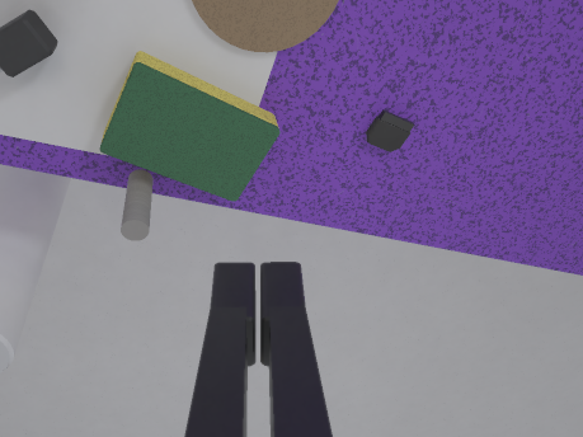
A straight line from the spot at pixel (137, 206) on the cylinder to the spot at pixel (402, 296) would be 1.821 m long.
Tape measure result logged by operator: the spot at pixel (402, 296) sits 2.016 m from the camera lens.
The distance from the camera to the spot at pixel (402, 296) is 2.016 m.
